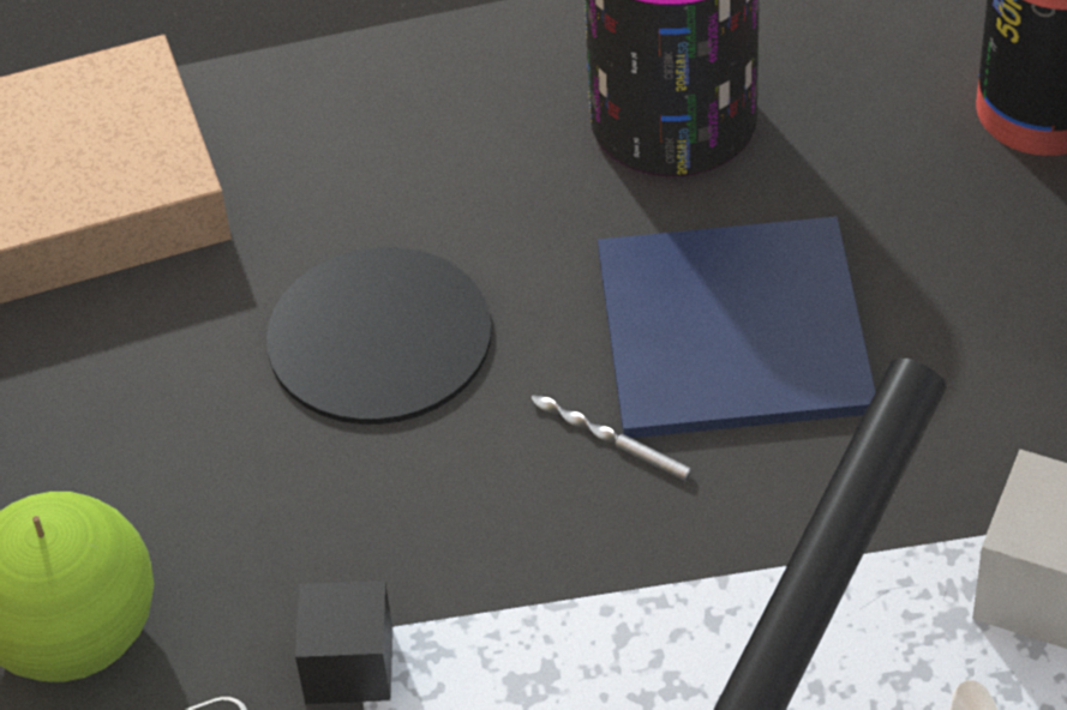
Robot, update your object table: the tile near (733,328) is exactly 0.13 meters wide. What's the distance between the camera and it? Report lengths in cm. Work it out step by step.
True size = 13.0 cm, as given
Edge pixels: (610, 339), (858, 314)
Apparent size = √((858 - 610)² + (339 - 314)²) = 249 px
Focal length ≈ 2680 px
Distance = focal length × true size / apparent size = 2680 × 13.0 / 249 = 139.9 cm
